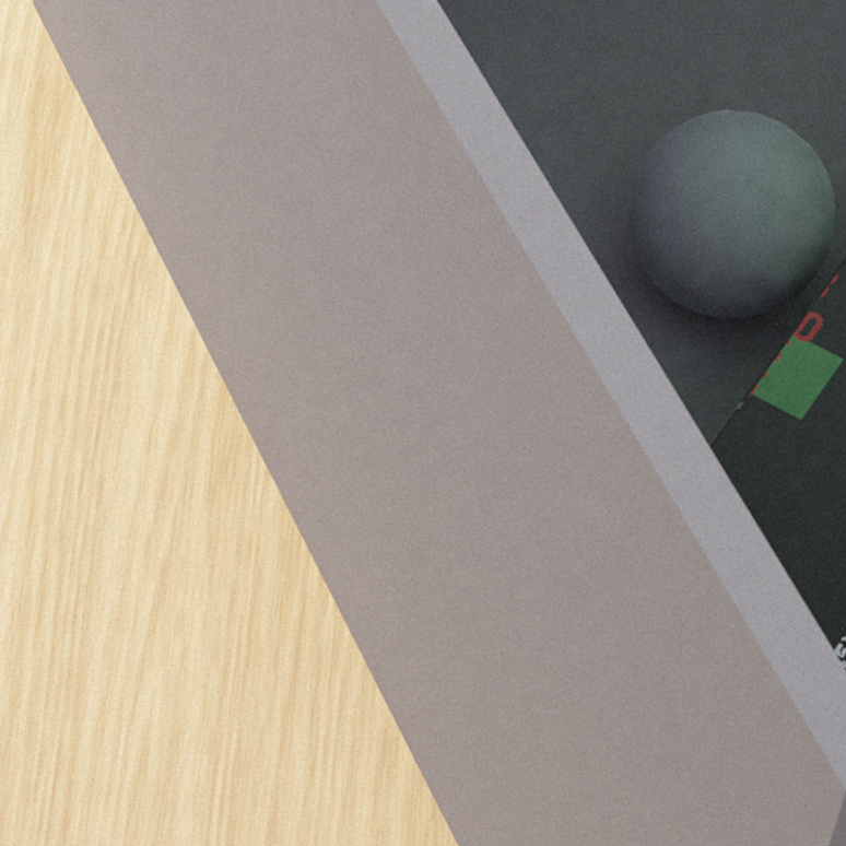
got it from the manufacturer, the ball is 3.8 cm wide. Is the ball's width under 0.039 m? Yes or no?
yes
